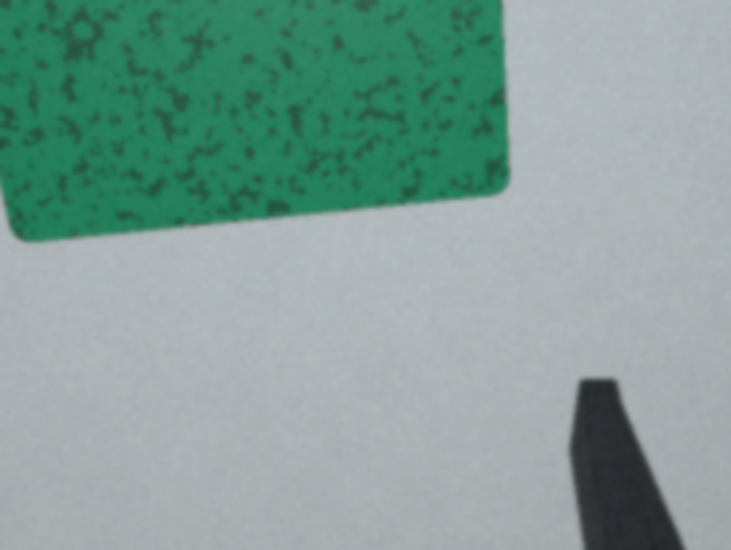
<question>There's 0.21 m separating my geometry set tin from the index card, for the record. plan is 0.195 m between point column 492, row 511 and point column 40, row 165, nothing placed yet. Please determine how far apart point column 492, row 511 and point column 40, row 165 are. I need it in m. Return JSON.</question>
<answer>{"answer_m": 0.274}</answer>
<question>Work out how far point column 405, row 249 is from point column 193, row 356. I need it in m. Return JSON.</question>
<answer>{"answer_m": 0.109}</answer>
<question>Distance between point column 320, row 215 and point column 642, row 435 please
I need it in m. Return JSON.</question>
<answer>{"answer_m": 0.196}</answer>
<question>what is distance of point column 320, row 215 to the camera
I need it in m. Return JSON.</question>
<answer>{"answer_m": 0.444}</answer>
